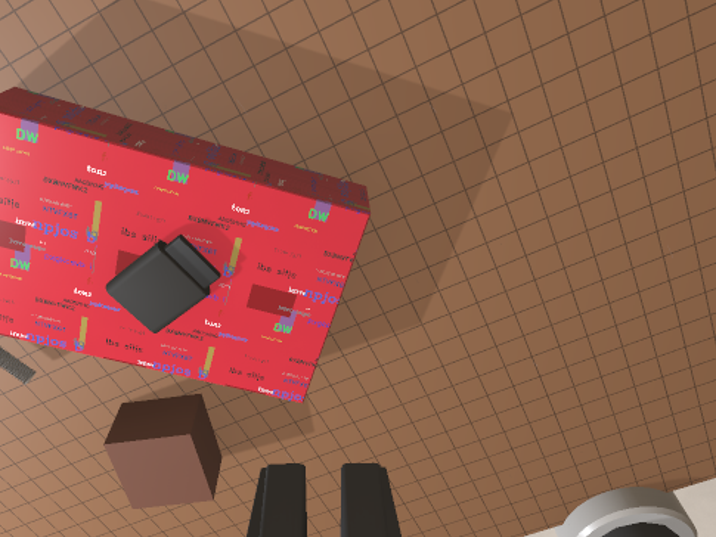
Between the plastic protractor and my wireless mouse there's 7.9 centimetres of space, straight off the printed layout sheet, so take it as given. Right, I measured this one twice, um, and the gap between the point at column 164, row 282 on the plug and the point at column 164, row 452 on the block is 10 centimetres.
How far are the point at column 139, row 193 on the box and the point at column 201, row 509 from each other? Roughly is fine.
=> 21 centimetres.
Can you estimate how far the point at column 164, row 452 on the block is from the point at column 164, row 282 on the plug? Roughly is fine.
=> 10 centimetres.
